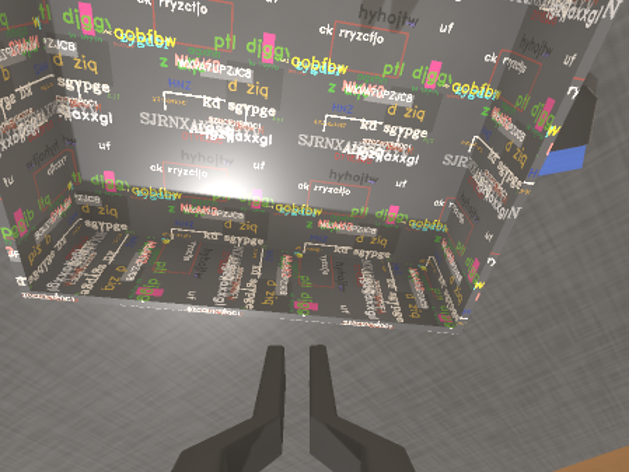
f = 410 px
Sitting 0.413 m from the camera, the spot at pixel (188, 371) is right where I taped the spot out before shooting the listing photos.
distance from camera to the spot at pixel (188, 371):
0.413 m
